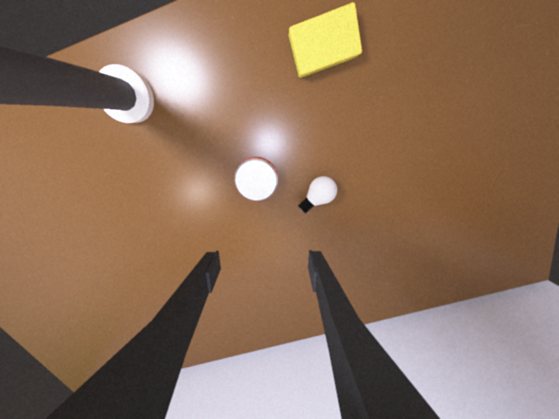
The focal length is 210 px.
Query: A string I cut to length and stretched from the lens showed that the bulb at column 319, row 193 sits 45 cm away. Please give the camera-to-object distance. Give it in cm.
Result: 45 cm
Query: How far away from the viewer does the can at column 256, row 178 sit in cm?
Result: 45.5 cm
